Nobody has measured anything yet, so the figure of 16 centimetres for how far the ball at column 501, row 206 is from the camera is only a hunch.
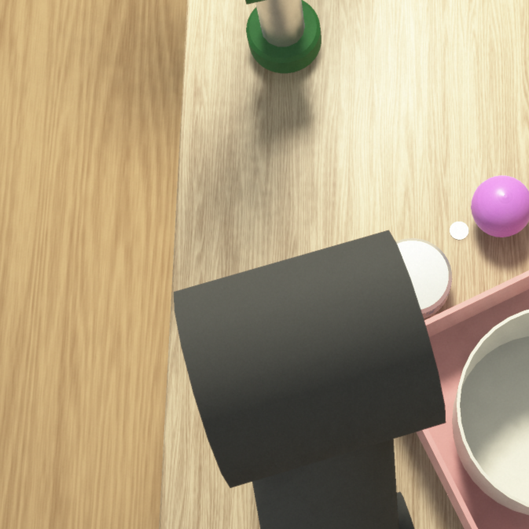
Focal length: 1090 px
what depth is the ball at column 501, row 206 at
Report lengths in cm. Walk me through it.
True size ~ 6.4 cm
Endpoints: (480, 227), (523, 185)
Size in the image = sqrt((523 - 480)**2 + (227 - 185)**2) = 60 px
Depth = focal length * true size / size in the image = 1090 * 6.4 / 60 = 116.3 cm
